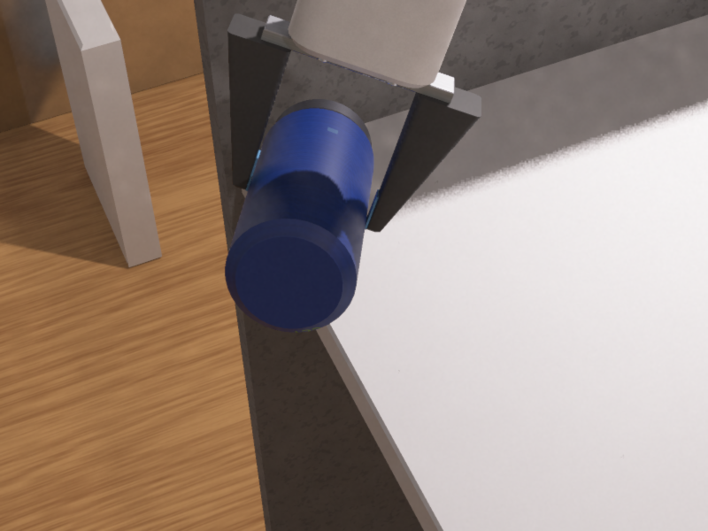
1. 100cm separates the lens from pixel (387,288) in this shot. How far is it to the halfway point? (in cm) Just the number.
50
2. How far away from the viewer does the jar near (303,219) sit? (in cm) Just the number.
75.7
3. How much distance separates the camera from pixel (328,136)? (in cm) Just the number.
85.2
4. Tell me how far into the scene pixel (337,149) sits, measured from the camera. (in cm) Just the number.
84.4
